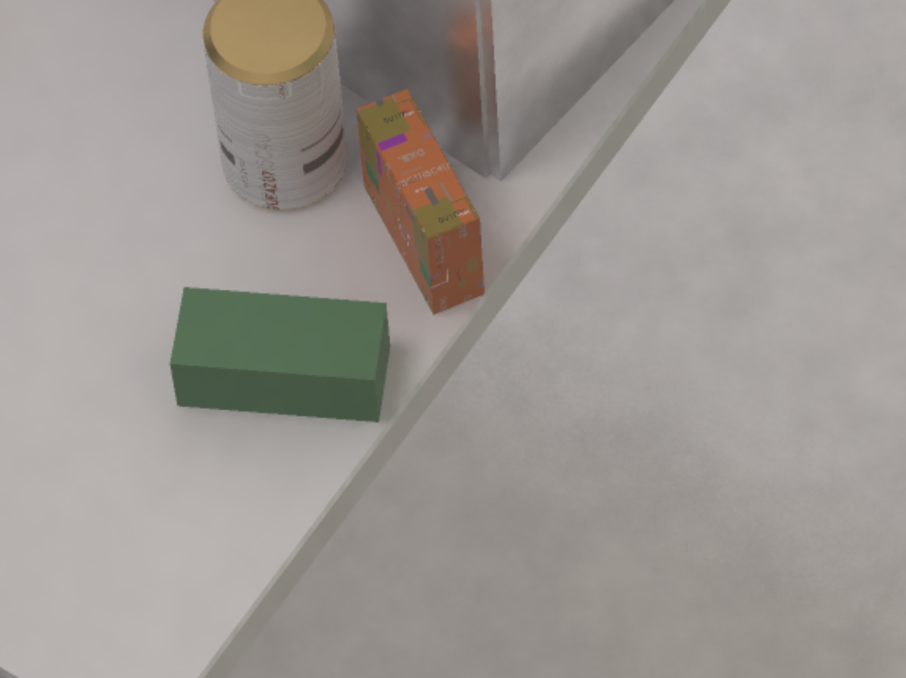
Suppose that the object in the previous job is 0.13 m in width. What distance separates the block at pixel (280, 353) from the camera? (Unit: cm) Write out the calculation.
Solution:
True span ≈ 6.0 cm
Edges: (275, 414), (284, 296)
Span in pixels = √((284 - 275)² + (414 - 296)²) = 118 px
Focal length ≈ 4370 px
Depth = focal length × true span / span in pixels = 4370 × 6.0 / 118 = 222.2 cm
